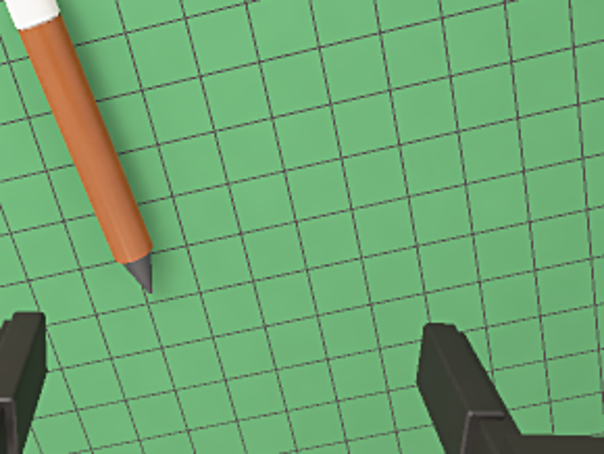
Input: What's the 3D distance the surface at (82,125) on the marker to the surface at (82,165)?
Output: 0.015m
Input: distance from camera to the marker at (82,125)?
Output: 0.273m
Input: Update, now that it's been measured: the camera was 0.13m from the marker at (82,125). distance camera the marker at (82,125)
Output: 0.13m
